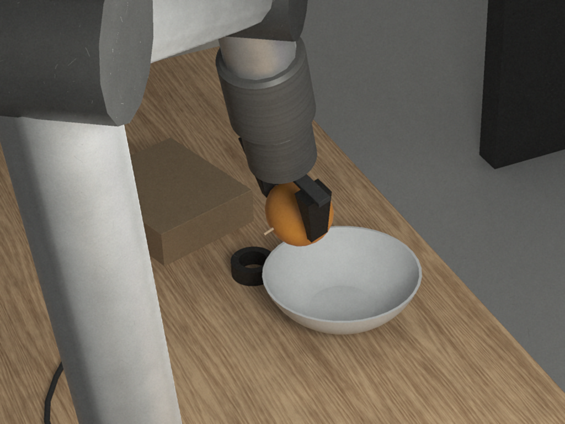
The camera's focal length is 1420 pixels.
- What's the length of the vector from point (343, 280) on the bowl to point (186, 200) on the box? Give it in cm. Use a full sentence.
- A string stretched from point (343, 280) on the bowl to point (186, 200) on the box would measure 21.5 cm.
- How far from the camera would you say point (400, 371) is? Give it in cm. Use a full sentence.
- Along the camera's viewing axis, point (400, 371) is 147.9 cm out.
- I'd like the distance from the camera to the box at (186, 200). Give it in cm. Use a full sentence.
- The camera is separated from the box at (186, 200) by 166.9 cm.
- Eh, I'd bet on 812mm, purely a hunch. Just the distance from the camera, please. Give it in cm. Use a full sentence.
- Relative to the camera, the box at (186, 200) sits at a depth of 166.9 cm.
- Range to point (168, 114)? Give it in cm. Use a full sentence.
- The range from the camera to point (168, 114) is 192.4 cm.
